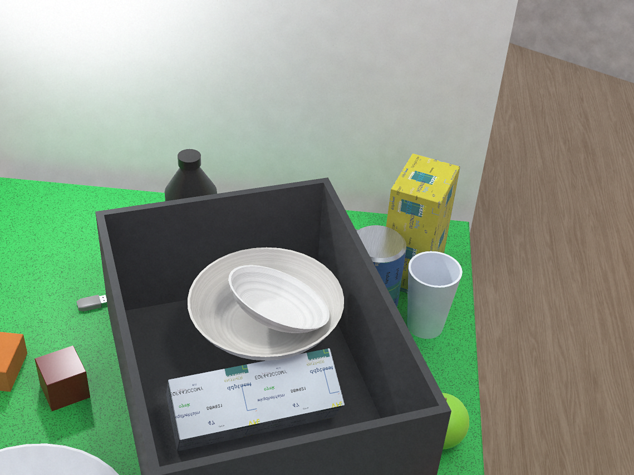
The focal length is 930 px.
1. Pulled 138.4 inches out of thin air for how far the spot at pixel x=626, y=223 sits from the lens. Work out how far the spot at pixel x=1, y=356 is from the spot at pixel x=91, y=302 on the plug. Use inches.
That's roughly 6 inches.
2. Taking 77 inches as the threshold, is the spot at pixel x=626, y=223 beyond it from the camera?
Yep
